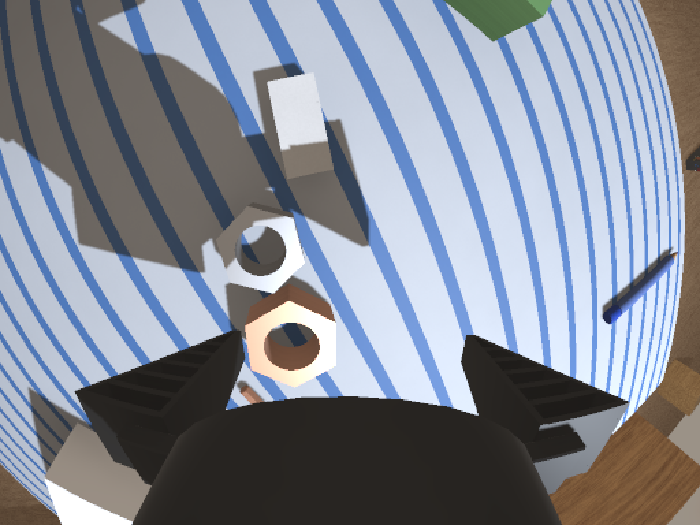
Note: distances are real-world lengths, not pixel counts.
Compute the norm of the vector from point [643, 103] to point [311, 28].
257 mm
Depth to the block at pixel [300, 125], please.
Its depth is about 115 mm.
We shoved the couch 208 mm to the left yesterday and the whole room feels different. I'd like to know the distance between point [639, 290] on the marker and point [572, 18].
Approximately 218 mm.
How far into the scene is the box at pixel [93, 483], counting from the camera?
Roughly 116 mm from the viewpoint.
